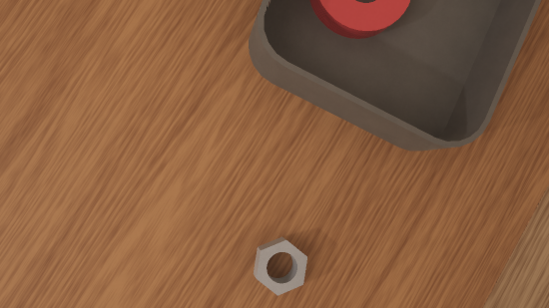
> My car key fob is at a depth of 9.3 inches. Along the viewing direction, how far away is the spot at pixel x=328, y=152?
13.6 inches.
